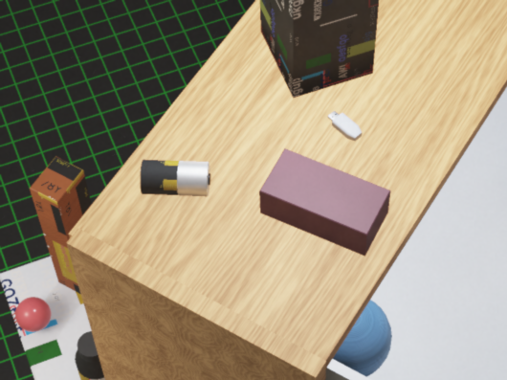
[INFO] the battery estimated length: 0.052m
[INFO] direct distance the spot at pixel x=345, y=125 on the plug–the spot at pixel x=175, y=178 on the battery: 0.142m
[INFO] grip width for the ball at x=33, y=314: 0.038m
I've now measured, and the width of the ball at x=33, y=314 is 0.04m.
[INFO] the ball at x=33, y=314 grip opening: 0.04m
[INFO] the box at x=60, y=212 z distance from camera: 1.455m
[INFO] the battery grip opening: 0.026m
